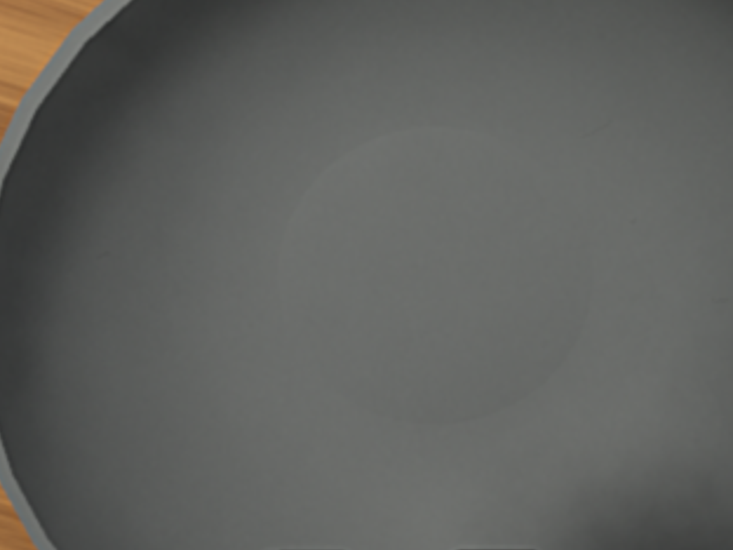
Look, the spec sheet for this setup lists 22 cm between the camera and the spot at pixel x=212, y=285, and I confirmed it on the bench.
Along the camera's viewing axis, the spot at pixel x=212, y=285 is 22 cm out.
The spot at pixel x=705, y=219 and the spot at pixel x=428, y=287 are 5.5 cm apart.
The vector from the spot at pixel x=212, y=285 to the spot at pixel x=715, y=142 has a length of 9.9 cm.
